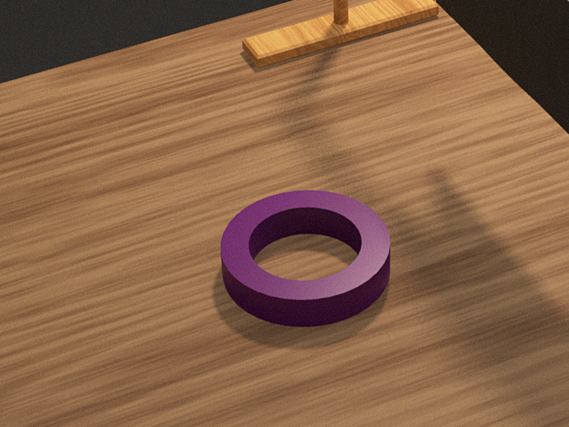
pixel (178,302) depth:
1189 mm
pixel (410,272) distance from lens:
1203 mm
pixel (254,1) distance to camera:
3108 mm
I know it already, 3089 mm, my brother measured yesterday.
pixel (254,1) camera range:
3089 mm
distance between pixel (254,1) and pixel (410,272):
1942 mm
